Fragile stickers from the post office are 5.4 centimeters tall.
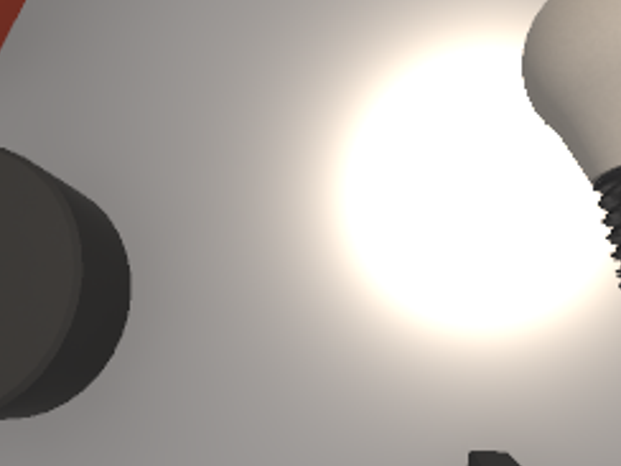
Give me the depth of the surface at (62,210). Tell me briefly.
Roughly 10.9 centimeters.
